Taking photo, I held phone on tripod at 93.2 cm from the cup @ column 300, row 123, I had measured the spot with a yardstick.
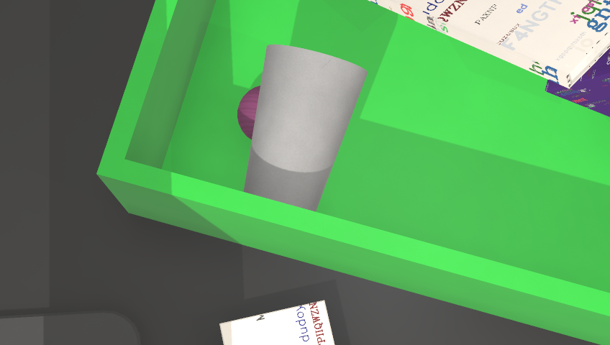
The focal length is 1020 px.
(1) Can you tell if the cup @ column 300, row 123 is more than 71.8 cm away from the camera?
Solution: Yes.
